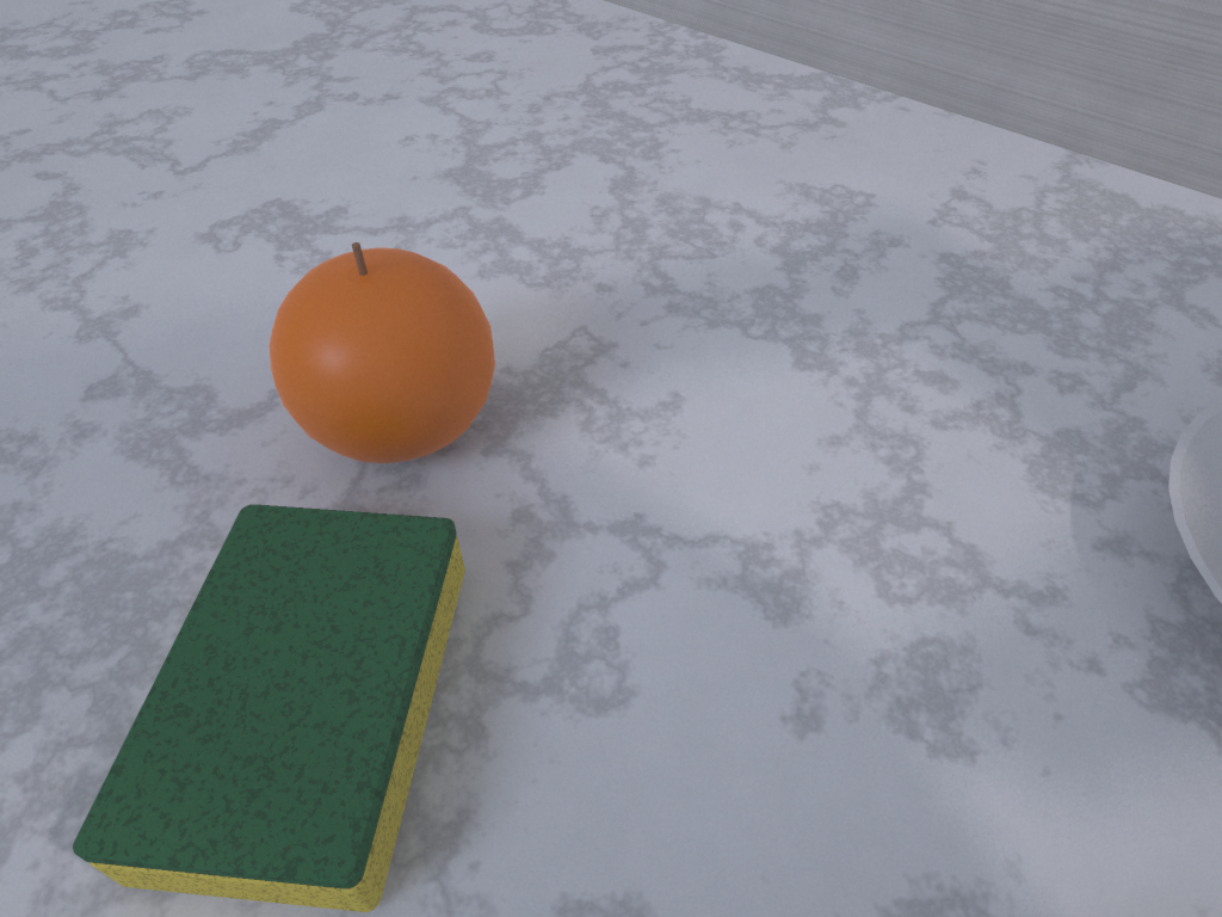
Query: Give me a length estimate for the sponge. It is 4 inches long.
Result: 4 inches
